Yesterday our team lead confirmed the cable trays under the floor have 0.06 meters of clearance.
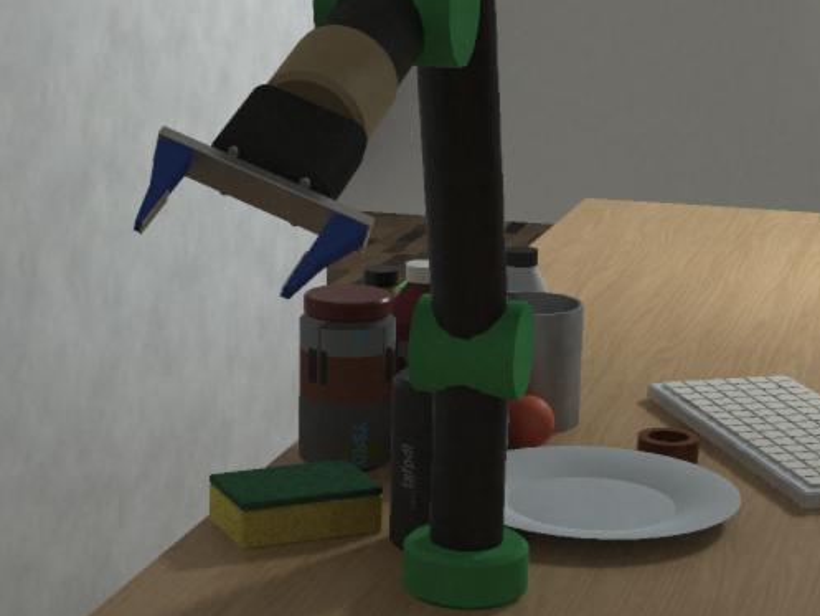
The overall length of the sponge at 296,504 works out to 0.12 meters.
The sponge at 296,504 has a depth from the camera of 1.44 meters.
